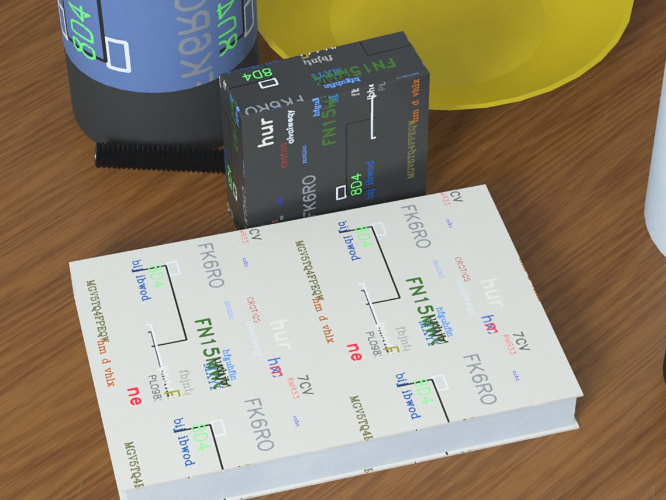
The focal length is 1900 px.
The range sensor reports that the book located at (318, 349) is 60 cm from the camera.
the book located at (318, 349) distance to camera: 60 cm
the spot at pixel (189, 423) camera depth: 58 cm
